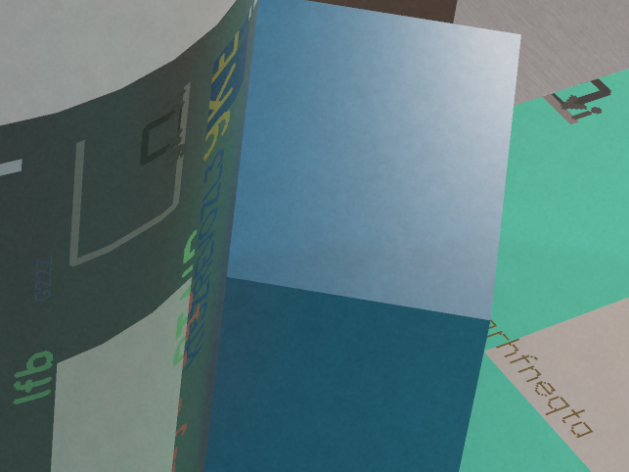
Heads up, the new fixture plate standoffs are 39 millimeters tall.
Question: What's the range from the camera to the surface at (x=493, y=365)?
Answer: Estimated at 423 millimeters.

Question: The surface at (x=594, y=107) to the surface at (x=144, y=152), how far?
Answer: ~252 millimeters

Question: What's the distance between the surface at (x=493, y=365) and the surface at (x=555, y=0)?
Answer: Somewhere around 1631 millimeters.

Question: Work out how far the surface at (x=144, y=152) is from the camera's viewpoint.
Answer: It's 234 millimeters away.

